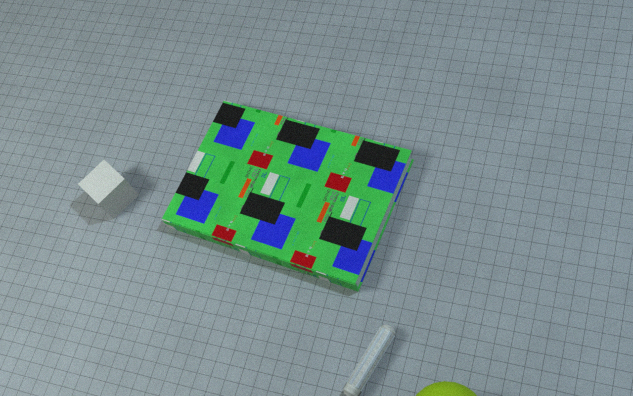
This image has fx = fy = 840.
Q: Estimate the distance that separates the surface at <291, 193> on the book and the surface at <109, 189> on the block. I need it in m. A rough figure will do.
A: ~0.19 meters.
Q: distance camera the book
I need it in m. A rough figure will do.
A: ~0.85 meters.
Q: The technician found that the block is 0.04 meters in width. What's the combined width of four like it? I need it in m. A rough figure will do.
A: 0.16 meters.
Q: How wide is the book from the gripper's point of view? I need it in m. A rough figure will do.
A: ~0.17 meters.
